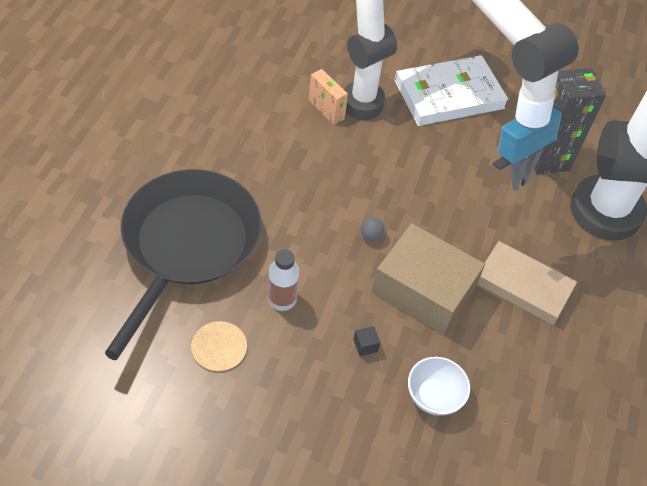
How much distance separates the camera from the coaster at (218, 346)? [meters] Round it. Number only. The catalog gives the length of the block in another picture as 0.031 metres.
1.4
